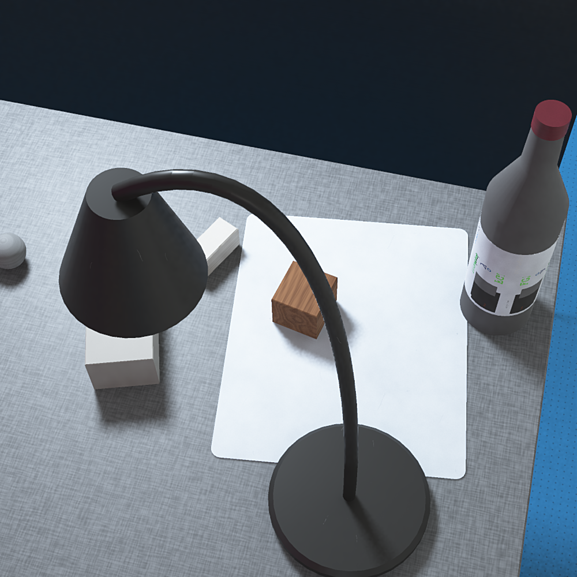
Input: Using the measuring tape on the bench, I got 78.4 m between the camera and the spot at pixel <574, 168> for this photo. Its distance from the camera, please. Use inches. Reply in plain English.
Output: 78.4 m can't be right. It looks like about 78.4 inches.
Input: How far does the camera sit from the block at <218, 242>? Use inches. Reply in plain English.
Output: Estimated at 43.2 inches.
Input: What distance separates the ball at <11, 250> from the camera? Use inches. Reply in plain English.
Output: Maybe 43 inches.
